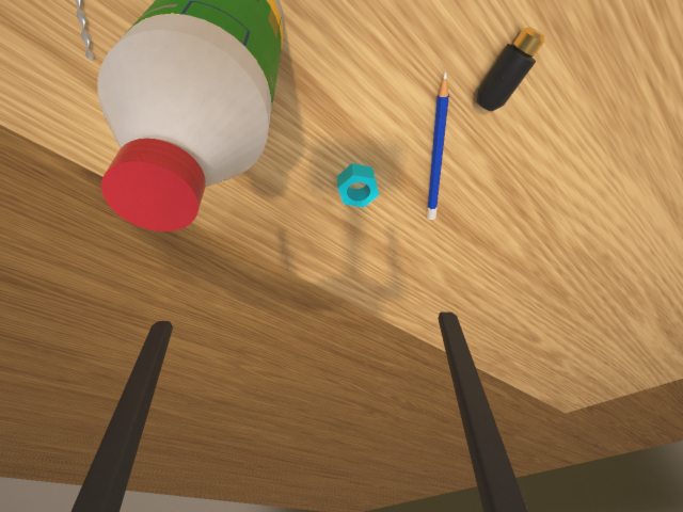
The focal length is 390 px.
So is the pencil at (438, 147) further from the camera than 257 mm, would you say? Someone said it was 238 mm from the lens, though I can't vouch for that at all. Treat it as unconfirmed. Yes
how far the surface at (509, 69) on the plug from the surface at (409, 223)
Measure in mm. About 164 mm
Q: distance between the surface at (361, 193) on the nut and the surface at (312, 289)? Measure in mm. About 1155 mm
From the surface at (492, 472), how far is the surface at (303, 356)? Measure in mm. About 1850 mm
